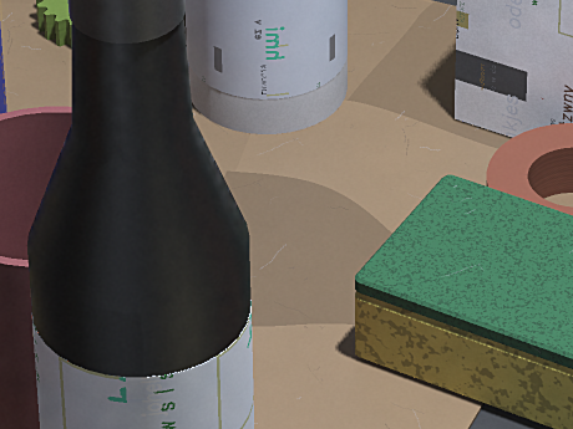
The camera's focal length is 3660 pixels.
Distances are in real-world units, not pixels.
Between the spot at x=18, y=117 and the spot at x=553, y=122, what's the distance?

20.6 cm

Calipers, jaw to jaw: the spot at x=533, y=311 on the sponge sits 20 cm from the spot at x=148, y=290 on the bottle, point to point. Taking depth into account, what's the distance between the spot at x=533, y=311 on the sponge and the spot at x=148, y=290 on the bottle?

20 cm

